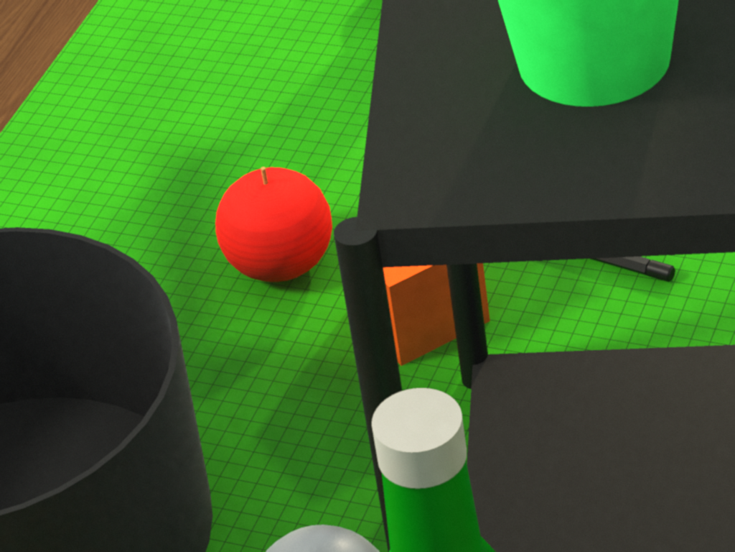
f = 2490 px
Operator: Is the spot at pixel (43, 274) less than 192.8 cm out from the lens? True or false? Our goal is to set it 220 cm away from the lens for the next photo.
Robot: True
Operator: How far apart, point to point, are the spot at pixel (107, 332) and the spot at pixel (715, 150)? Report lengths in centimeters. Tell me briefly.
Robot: 46.5 cm
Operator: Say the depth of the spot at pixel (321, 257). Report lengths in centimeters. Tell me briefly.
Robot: Estimated at 133.8 cm.
